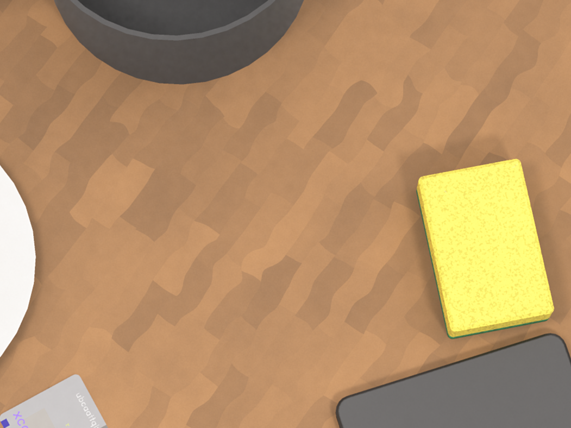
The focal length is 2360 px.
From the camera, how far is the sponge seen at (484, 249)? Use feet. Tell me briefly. It's 4.6 ft away.
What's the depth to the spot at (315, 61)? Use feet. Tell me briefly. Somewhere near 4.8 ft.
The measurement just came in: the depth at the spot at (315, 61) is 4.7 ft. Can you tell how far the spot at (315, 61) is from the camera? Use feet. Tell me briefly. 4.7 ft.
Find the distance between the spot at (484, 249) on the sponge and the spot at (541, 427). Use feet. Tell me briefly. Straight line: 0.4 ft.
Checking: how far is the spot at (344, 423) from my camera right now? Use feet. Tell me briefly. 4.5 ft.
